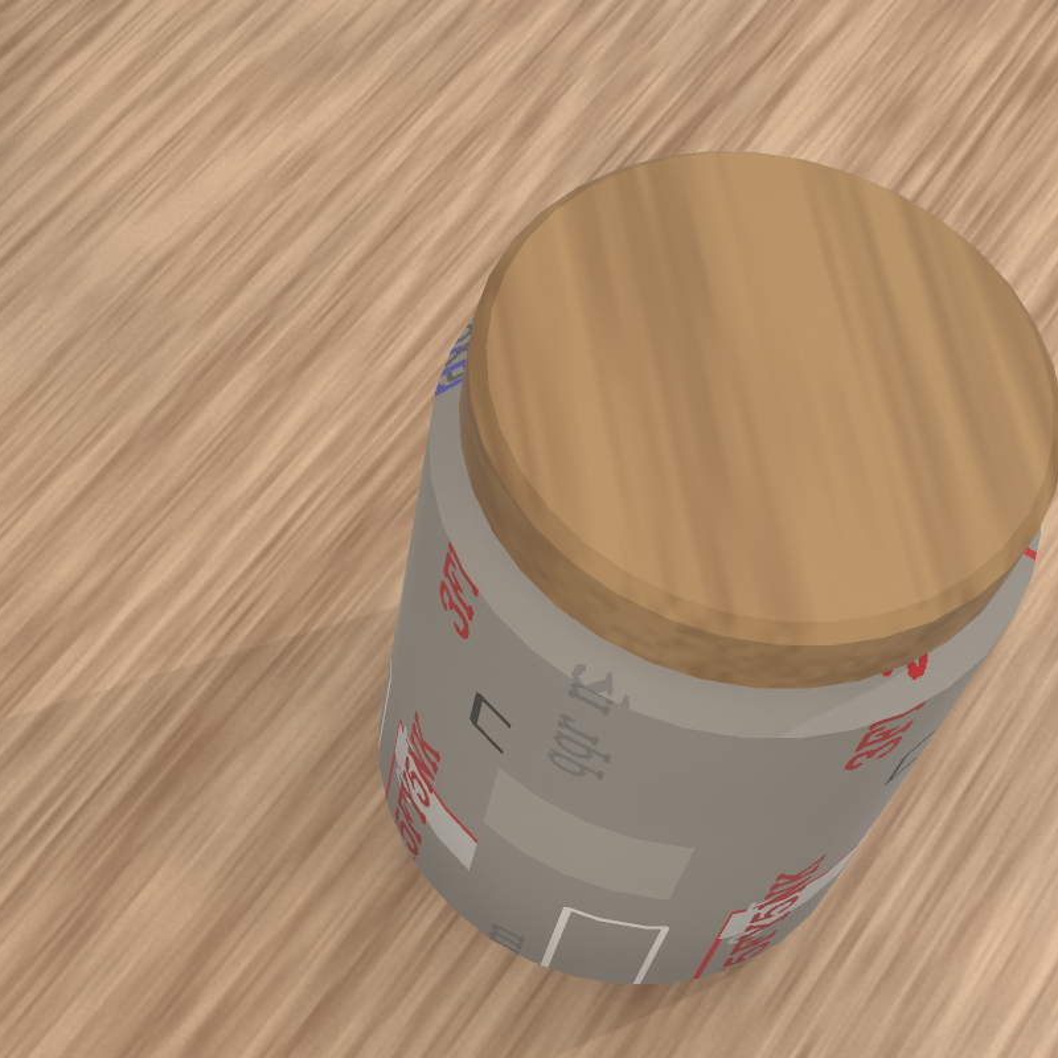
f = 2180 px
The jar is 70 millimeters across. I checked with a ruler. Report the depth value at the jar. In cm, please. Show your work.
Real size = 7.0 cm (your figure)
Edge pixels: (428, 432), (956, 700)
Size in pixels = √((956 − 428)² + (700 − 432)²) = 592 px
Distance from the camera = focal length × real size ÷ size in pixels = 2180 × 7.0 ÷ 592 = 25.8 cm
